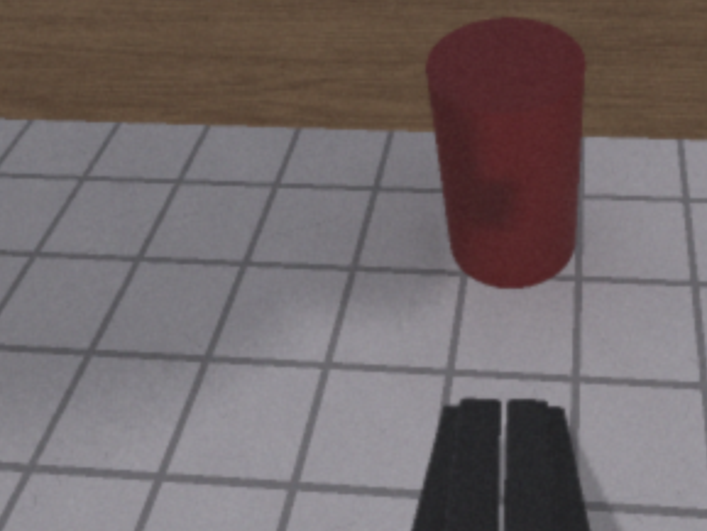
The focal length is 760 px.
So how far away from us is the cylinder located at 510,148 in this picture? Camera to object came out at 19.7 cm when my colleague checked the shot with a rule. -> 19.7 cm
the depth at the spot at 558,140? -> Around 19.9 cm
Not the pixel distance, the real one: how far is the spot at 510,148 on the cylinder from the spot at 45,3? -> Around 186.7 cm
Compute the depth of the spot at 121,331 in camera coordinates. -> Around 26.5 cm
